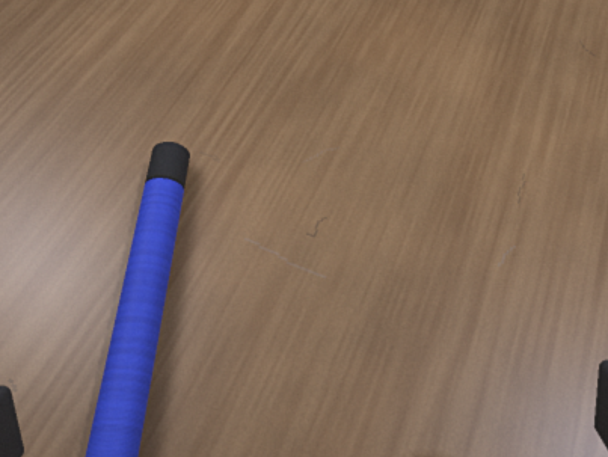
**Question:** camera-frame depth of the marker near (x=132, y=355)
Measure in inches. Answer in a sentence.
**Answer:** The camera is 6.2 inches from the marker near (x=132, y=355).

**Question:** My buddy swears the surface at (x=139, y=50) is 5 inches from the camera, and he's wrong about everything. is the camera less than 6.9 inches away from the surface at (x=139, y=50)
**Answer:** No

